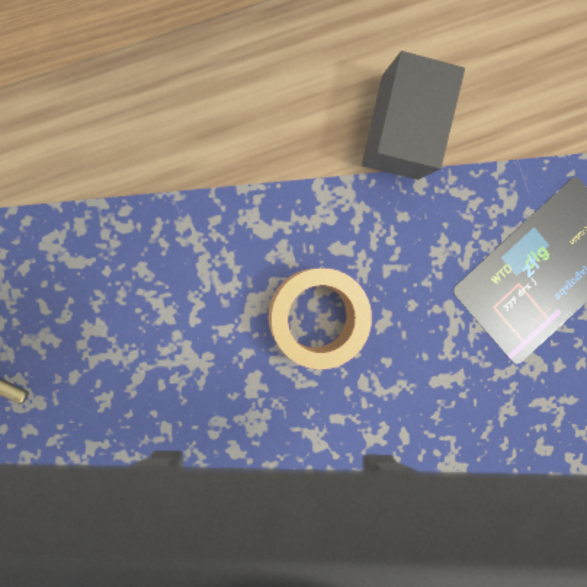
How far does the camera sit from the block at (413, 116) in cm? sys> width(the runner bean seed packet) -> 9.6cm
around 23.4 cm
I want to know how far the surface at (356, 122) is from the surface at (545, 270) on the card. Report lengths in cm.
around 12.3 cm
